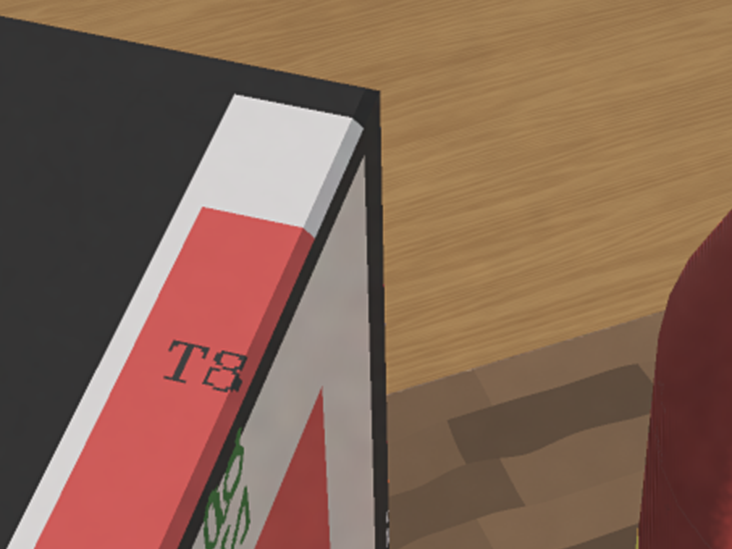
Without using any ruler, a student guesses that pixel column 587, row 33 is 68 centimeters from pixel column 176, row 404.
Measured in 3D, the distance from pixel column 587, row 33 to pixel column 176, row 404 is 189 centimeters.
